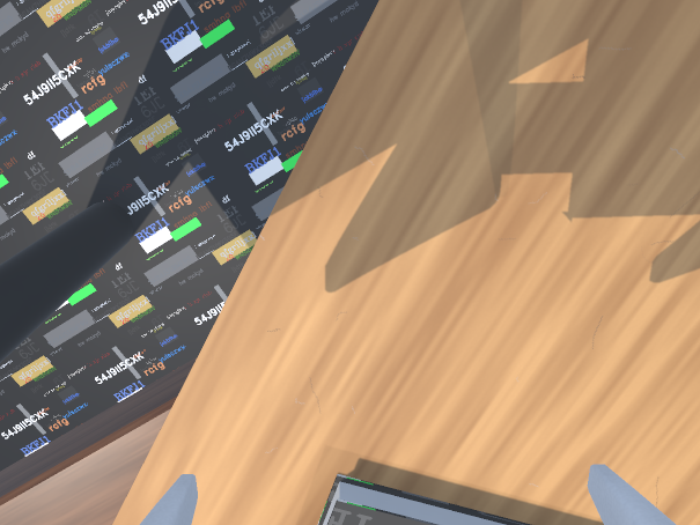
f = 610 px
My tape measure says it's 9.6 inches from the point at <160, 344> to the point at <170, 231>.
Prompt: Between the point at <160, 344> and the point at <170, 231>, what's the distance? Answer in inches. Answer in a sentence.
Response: You said it's 9.6 inches.

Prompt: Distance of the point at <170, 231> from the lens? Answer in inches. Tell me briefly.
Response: 46.3 inches.

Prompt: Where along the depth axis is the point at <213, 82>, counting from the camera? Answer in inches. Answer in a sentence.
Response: The depth is 42.8 inches.

